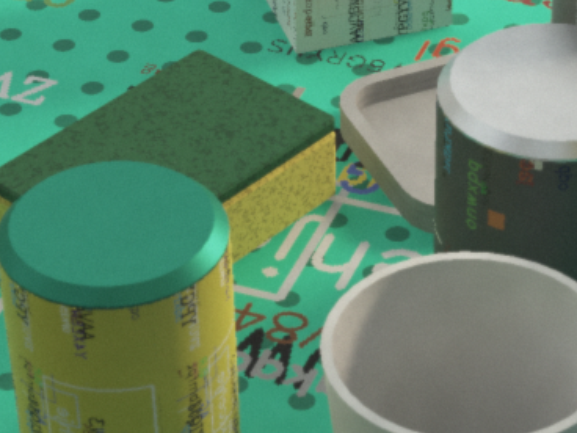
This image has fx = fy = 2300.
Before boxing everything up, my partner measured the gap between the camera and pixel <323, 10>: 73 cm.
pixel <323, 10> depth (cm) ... 73
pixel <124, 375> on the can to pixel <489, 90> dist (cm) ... 12.4
